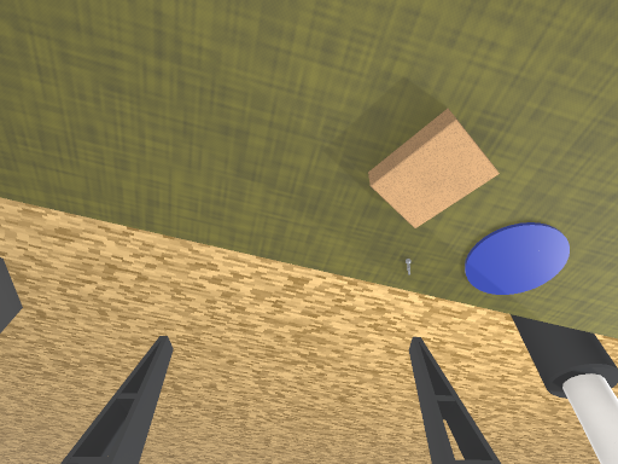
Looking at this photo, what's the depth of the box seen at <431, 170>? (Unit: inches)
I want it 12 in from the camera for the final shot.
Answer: 11
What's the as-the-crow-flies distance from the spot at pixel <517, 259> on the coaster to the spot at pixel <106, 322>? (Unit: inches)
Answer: 73
